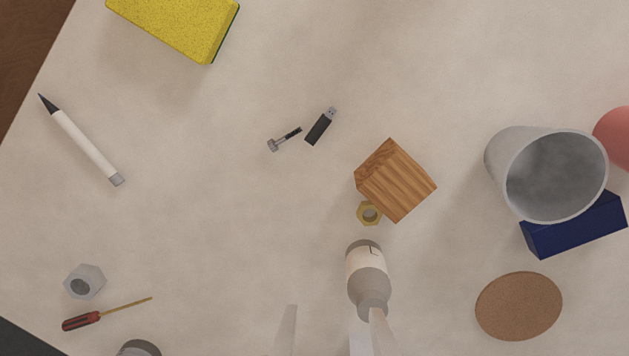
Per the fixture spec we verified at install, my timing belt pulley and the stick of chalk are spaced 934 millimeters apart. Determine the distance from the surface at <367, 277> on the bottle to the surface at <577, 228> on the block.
232 millimeters
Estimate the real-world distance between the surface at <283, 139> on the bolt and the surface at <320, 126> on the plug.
42 millimeters
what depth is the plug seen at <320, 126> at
379 millimeters
